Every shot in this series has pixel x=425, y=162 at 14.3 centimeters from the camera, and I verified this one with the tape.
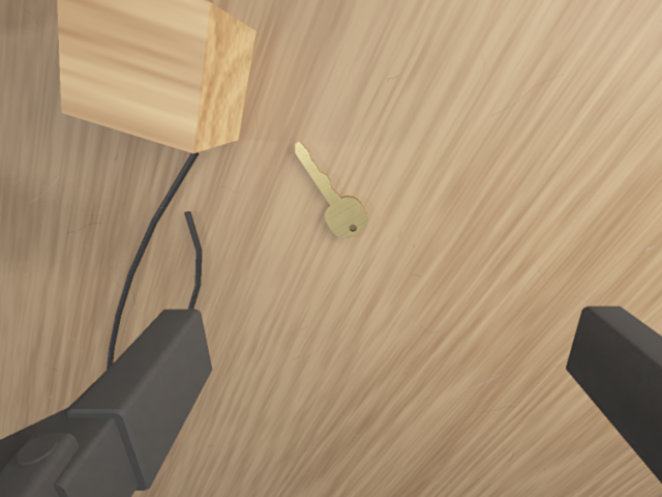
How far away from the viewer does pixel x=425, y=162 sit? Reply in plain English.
14.3 centimeters.
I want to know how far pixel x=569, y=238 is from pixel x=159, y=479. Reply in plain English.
I get 29.9 centimeters.
